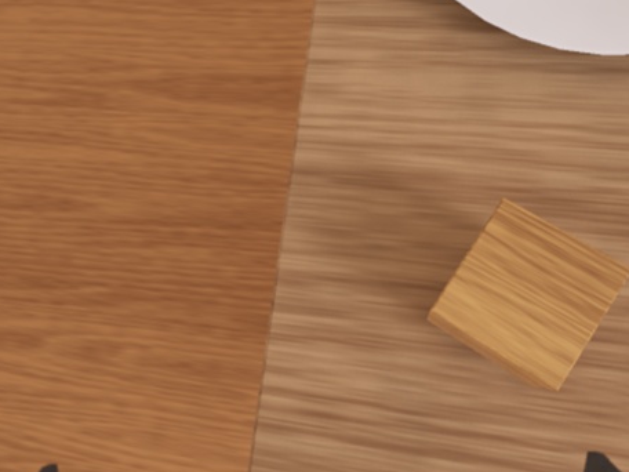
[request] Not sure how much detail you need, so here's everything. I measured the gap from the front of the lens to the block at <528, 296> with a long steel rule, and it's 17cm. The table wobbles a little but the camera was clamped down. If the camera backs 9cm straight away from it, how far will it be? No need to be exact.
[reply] 26cm.
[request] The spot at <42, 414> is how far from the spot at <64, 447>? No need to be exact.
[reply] 6cm.
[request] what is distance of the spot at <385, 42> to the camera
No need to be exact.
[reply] 23cm.
